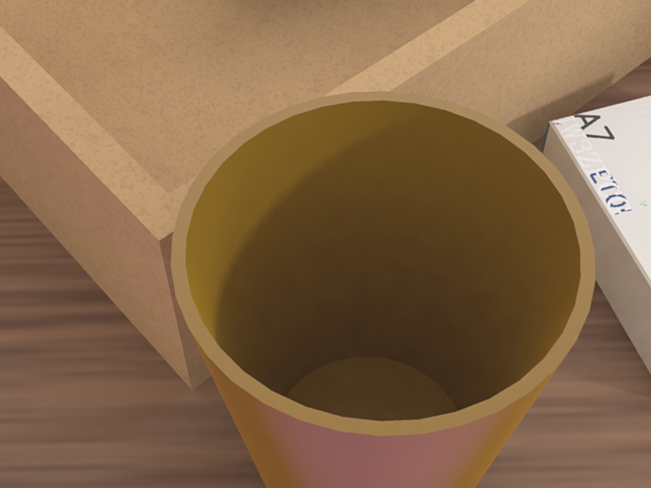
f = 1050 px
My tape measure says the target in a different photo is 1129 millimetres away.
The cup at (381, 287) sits 291 millimetres from the camera.
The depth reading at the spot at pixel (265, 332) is 280 millimetres.
